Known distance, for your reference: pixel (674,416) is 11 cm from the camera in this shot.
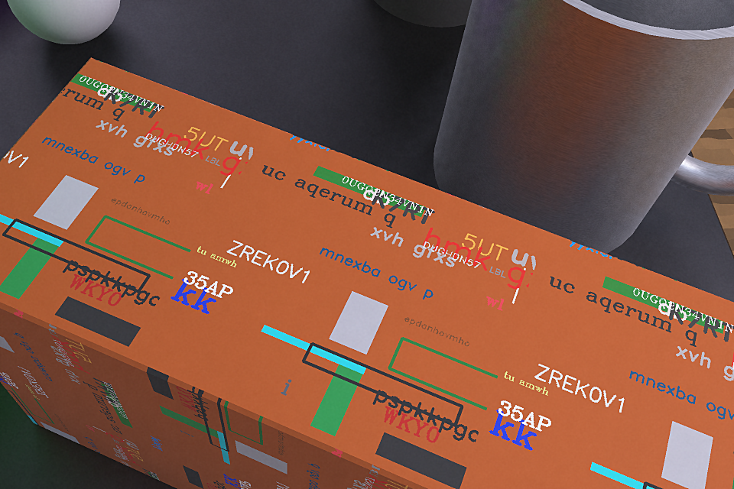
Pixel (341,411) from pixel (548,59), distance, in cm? 8.4 cm
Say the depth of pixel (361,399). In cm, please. 10.7 cm
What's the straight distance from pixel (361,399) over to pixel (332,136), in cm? 12.5 cm
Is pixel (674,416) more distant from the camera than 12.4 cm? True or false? false
